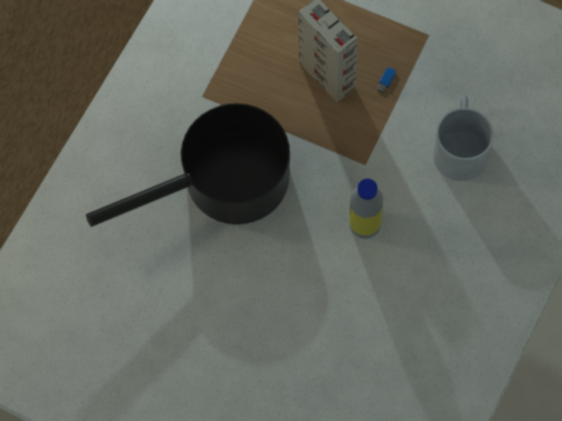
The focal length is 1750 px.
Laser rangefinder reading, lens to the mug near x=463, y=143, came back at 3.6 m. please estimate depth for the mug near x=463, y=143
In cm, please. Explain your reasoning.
Depth = 360.0 cm (from the question)
Answer: 360.0 cm
